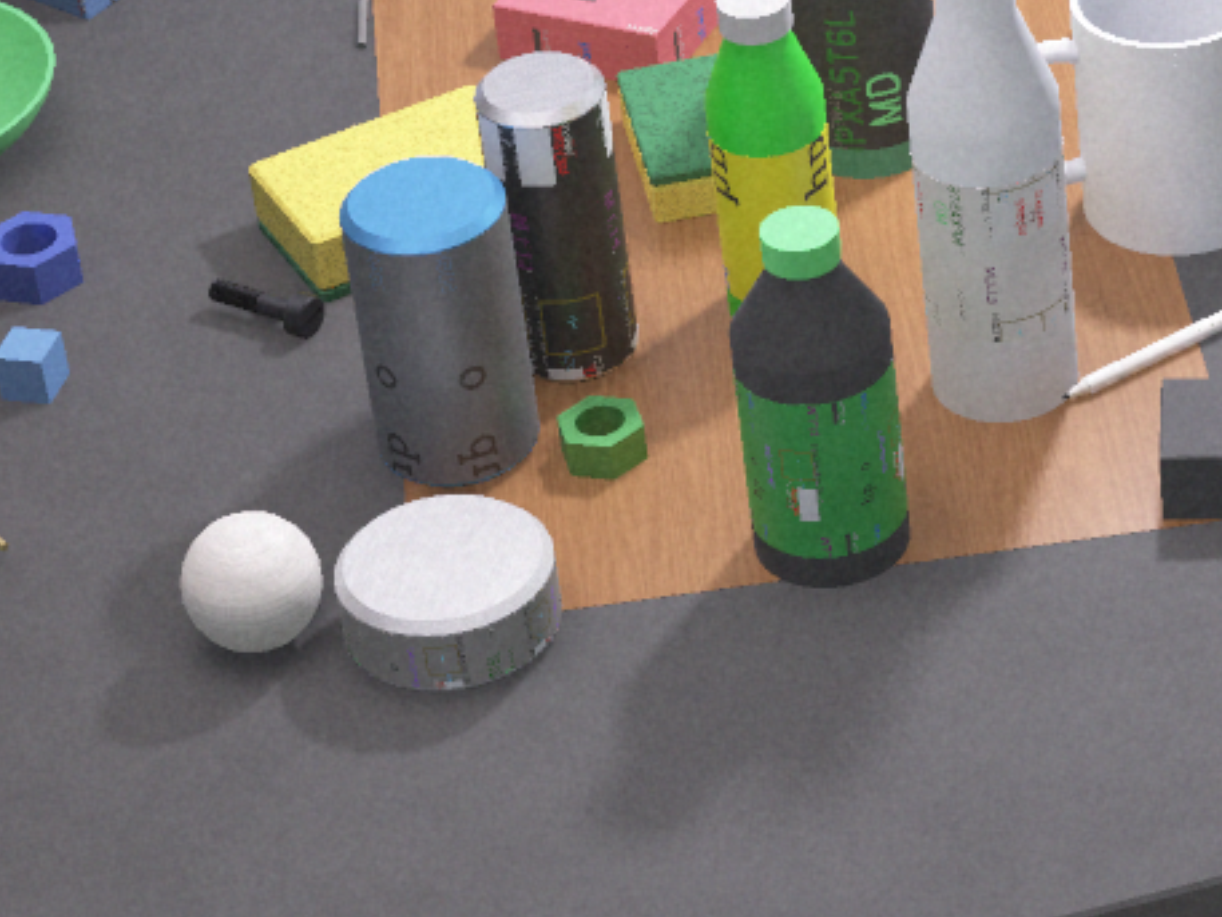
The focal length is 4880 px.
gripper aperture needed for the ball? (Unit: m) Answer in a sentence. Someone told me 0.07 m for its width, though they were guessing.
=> I'd estimate 0.05 m.
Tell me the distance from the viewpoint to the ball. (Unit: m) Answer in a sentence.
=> It's 1.85 m away.
